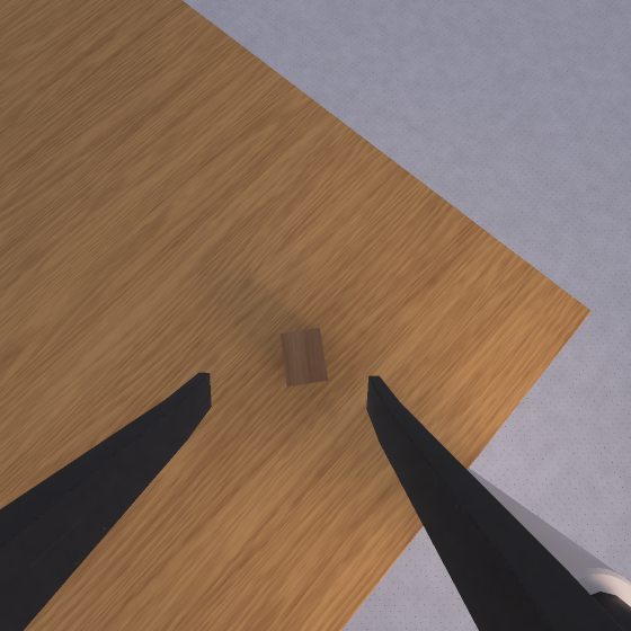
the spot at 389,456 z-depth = 9.8 cm
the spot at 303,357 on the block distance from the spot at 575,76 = 201.8 cm
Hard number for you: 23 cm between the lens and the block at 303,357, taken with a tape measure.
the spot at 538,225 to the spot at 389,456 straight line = 134.2 cm
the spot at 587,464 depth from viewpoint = 87.2 cm
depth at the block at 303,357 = 23 cm
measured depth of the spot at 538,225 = 103.4 cm
